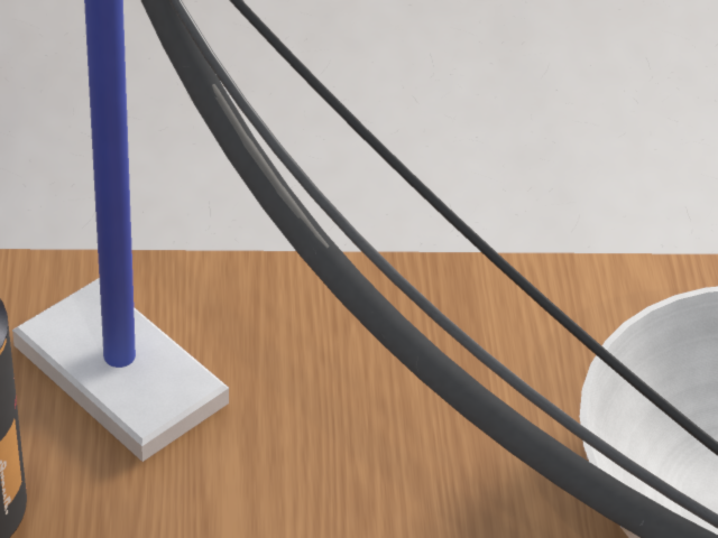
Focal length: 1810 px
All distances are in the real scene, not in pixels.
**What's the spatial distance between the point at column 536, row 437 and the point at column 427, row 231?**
166.2 cm.

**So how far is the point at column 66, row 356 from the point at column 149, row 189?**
147.6 cm.

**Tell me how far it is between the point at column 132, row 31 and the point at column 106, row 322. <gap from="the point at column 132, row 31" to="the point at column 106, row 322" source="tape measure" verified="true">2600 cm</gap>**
It looks closer to 175.9 cm, so I'd double-check that 2600 cm.

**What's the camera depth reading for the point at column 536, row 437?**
63 cm.

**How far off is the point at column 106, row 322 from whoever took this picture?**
82.4 cm.

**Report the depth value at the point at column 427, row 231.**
228.8 cm.

